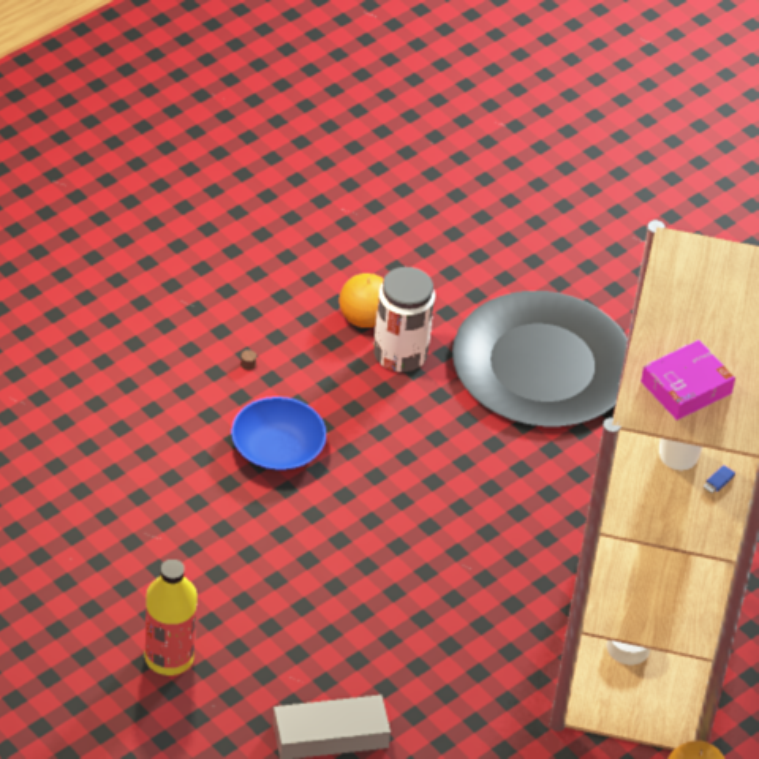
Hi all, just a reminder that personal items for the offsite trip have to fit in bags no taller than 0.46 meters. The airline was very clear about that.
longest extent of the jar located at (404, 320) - 0.15 meters
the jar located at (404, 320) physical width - 0.07 meters
